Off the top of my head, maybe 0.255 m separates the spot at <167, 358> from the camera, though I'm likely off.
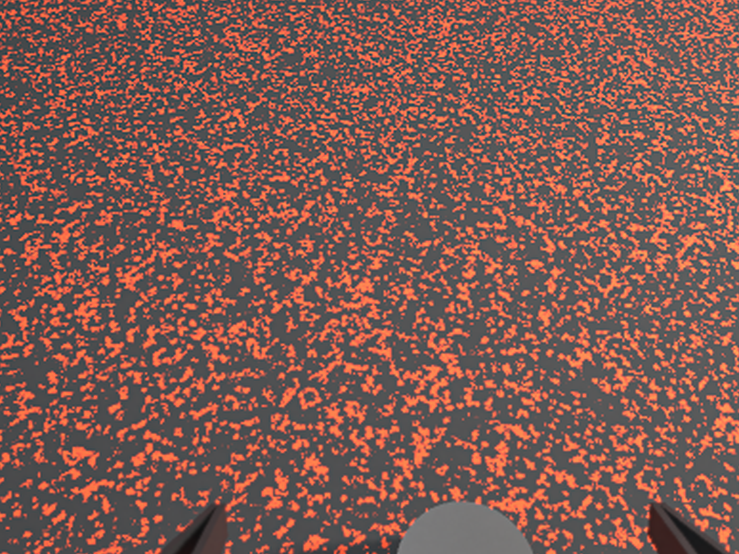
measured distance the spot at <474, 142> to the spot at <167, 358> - 0.204 m
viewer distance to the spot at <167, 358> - 0.282 m
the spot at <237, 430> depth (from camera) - 0.262 m
